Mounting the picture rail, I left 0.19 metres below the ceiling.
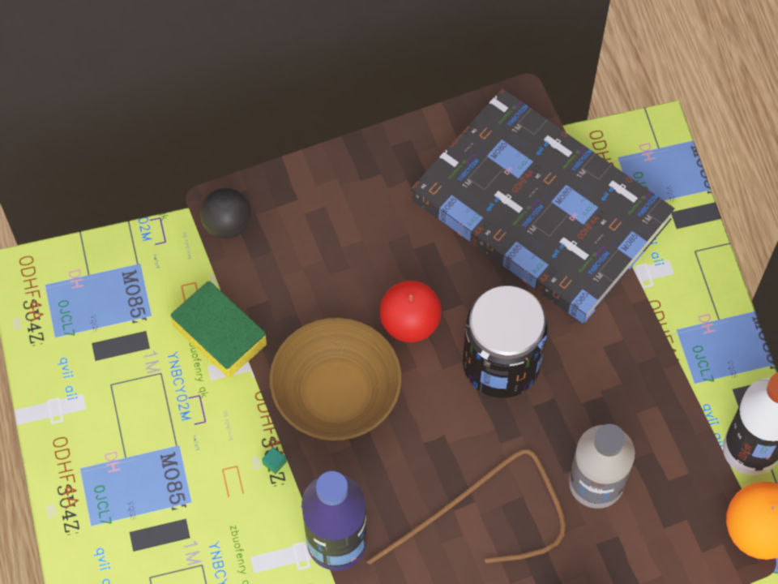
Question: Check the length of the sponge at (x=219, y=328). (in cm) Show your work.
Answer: Depth ≈ 203.9 cm
Edge pixels: (187, 299), (250, 358)
Apparent size = sqrt((250 - 187)^2 + (358 - 299)^2) = 86 px
Focal length ≈ 1880 px
Physical size = depth * apparent size / focal length = 203.9 * 86 / 1880 = 9.3 cm
